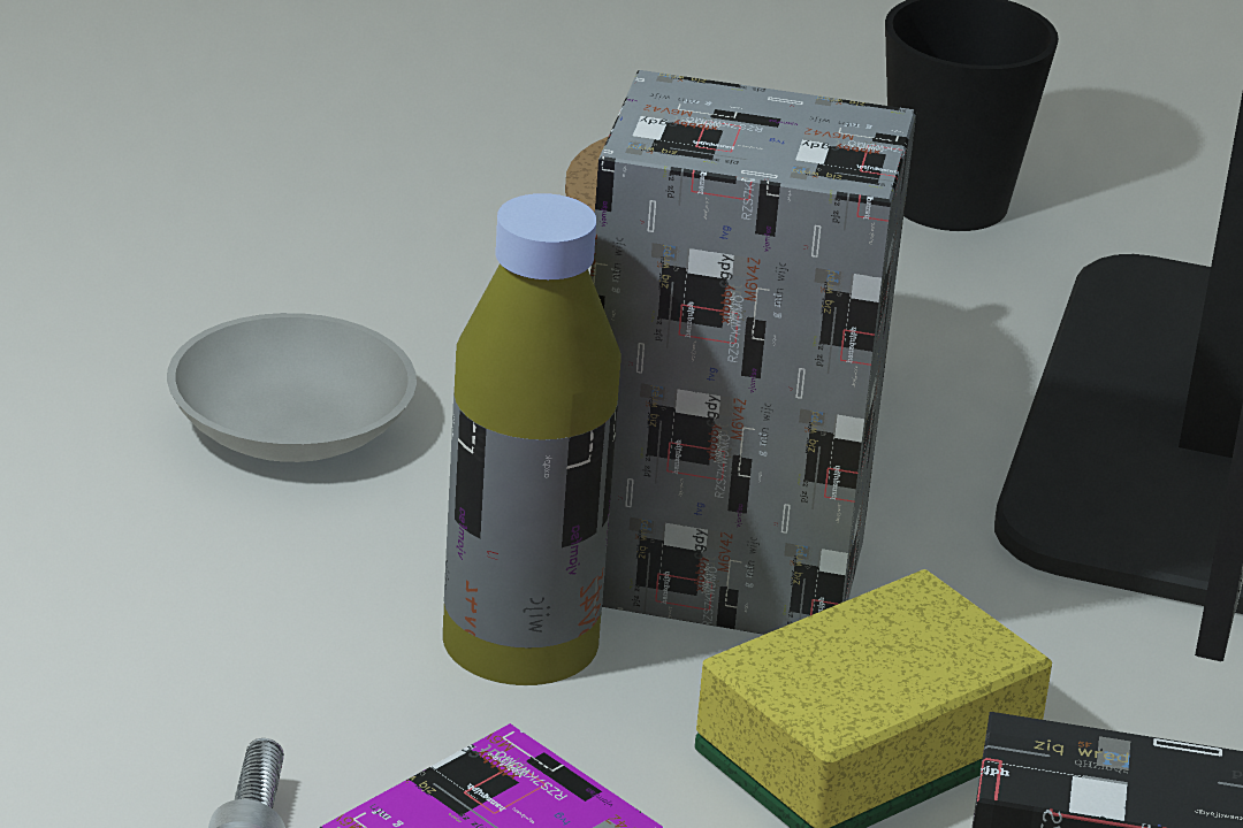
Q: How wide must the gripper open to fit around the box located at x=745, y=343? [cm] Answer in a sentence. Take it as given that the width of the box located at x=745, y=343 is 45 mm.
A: It's 4.5cm, as stated.
